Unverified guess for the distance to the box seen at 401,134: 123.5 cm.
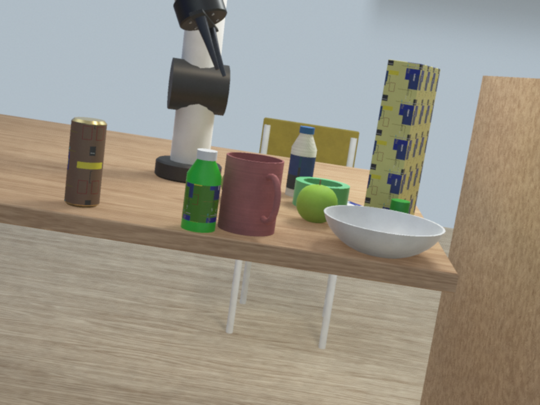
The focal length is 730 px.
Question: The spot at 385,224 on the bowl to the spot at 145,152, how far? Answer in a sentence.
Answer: It's about 78.3 cm.

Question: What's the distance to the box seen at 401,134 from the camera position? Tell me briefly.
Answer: Somewhere near 124.7 cm.

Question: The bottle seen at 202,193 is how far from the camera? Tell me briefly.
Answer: Somewhere near 107.3 cm.

